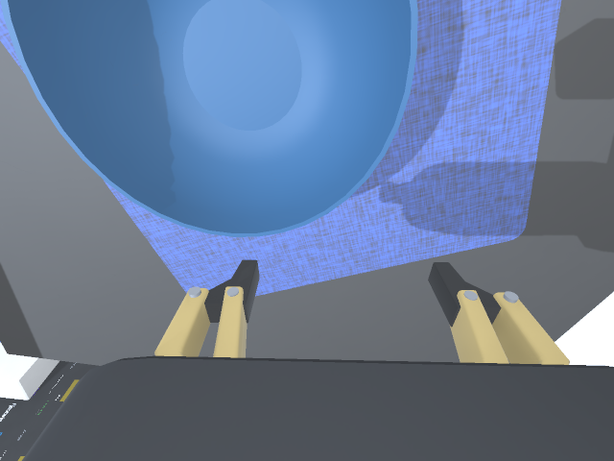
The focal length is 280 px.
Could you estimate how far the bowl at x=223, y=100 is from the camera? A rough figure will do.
Approximately 0.2m.

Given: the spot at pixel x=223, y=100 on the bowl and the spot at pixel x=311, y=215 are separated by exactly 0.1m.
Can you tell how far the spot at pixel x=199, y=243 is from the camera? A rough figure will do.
Approximately 0.26m.

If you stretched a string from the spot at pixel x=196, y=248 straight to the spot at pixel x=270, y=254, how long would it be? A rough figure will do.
Approximately 0.07m.

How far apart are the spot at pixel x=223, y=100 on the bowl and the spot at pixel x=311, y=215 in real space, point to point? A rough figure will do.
0.1m.

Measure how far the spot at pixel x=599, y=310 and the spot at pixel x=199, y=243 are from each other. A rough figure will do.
Approximately 0.51m.

